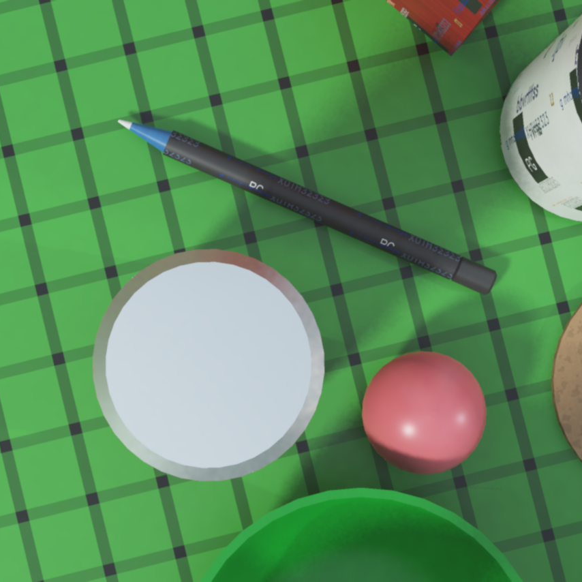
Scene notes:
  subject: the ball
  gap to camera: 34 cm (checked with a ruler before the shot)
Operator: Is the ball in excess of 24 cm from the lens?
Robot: yep
